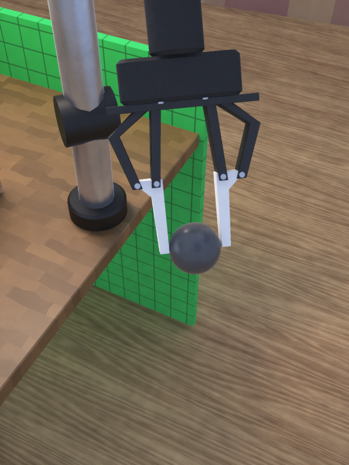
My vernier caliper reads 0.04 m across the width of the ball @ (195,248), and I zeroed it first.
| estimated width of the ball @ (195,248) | 0.04 m |
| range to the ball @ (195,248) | 0.43 m |
